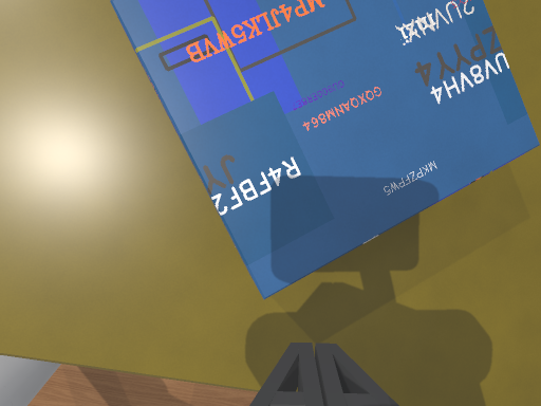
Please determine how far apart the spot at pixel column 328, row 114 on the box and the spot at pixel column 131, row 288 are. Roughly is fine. 0.12 m
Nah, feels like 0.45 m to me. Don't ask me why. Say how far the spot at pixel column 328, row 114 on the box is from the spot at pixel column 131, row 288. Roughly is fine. 0.12 m
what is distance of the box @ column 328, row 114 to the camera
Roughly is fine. 0.14 m
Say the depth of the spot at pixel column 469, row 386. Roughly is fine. 0.21 m
